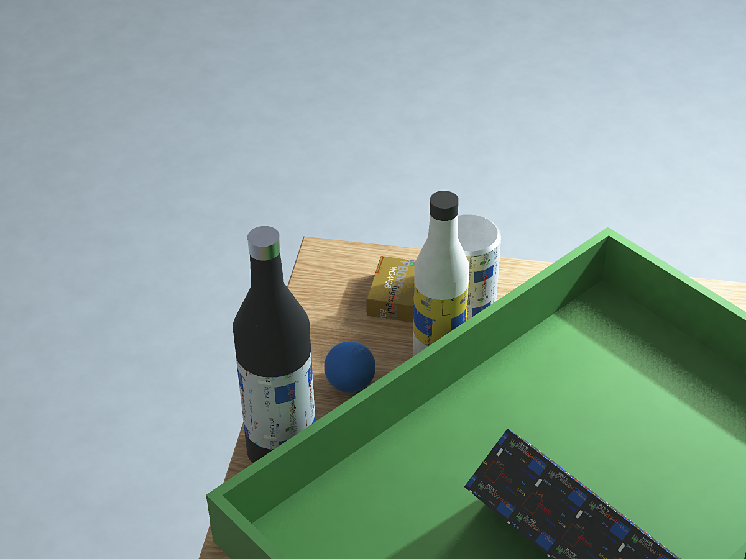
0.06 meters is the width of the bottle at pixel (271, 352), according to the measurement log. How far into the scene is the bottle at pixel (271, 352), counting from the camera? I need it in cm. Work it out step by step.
Physical span ≈ 6.0 cm (given)
Edge pixels: (235, 347), (309, 338)
Apparent span = √((309 - 235)² + (347 - 338)²) = 75 px
Focal length ≈ 1300 px
Depth = focal length · physical span / apparent span = 1300 · 6.0 / 75 = 104.0 cm
